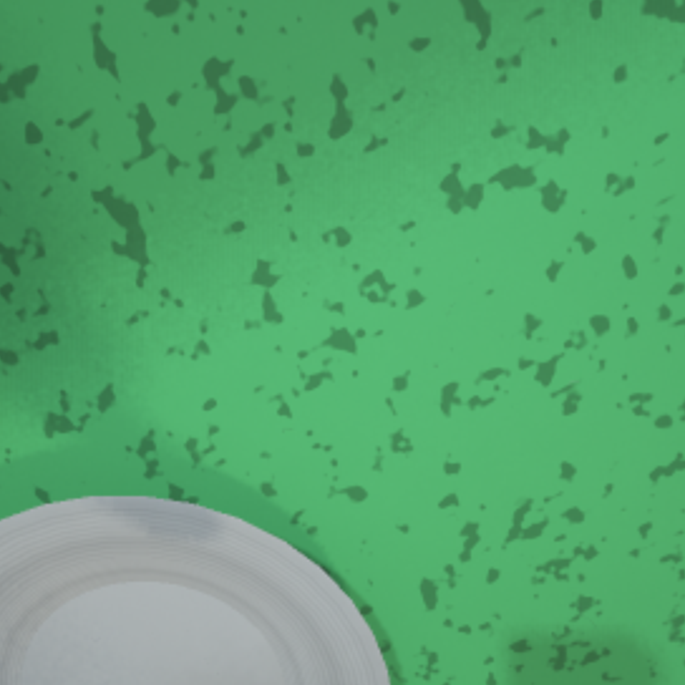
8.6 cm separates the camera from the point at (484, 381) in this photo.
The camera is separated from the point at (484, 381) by 8.6 cm.
